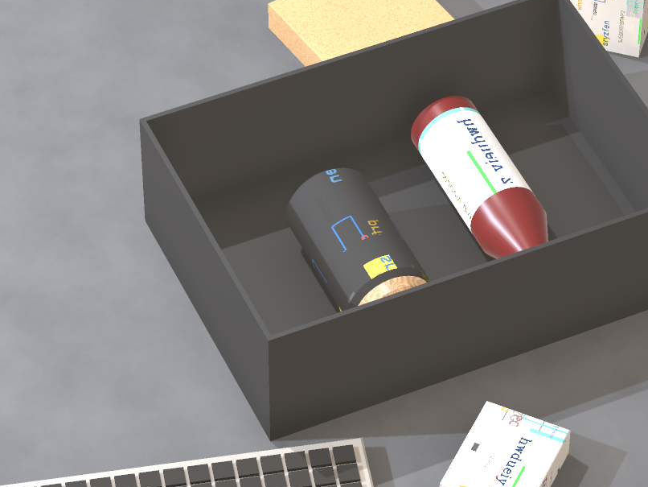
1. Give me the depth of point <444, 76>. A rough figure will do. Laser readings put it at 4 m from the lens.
Based on your figure, 4 m.
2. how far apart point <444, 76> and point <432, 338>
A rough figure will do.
It comes to 0.4 m.
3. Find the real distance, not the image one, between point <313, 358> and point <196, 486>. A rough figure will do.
I get 0.2 m.
